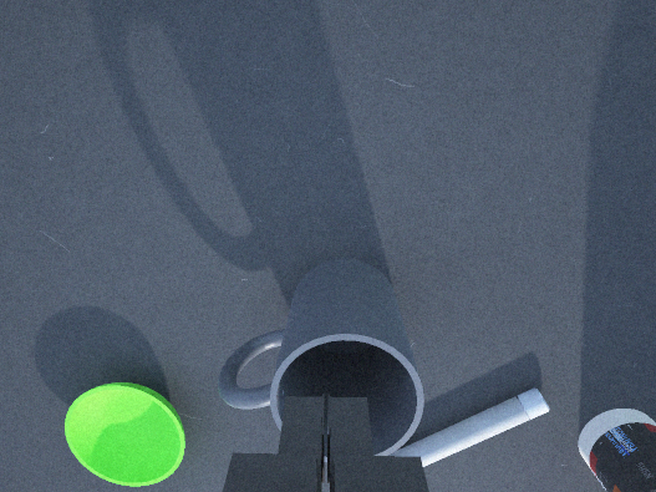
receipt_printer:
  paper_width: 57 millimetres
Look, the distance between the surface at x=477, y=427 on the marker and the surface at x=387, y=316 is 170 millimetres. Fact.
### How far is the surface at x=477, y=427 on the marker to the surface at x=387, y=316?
170 millimetres.

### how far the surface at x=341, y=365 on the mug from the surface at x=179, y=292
About 141 millimetres.

